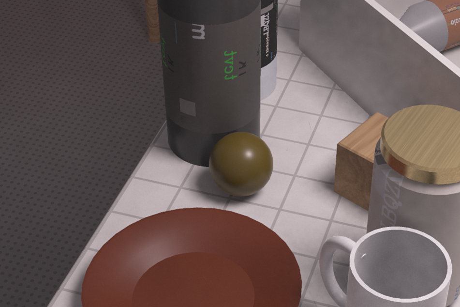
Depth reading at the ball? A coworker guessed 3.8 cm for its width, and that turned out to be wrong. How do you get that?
Actual span: about 5.5 cm
Endpoints: (209, 164), (273, 164)
Apparent span = 273 - 209 = 64 px
Focal length: about 960 px
Depth = focal length * actual span / apparent span = 960 * 5.5 / 64 = 82.5 cm
